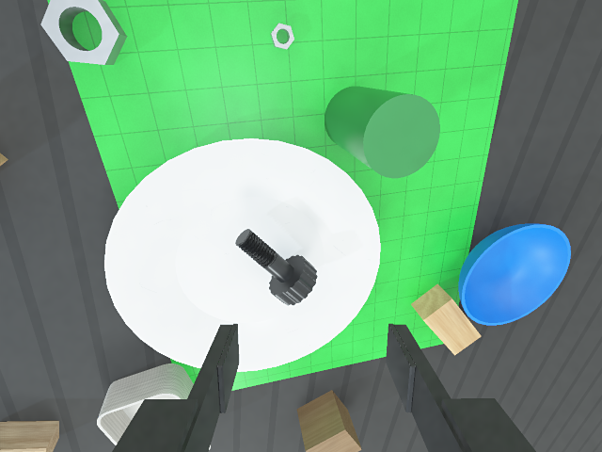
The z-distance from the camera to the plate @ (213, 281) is 27.2cm.
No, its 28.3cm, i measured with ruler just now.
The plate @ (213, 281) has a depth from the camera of 28.3cm.
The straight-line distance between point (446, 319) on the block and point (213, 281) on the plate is 23.5cm.
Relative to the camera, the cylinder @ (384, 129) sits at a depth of 17.6cm.
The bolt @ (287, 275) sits 26.3cm from the camera.
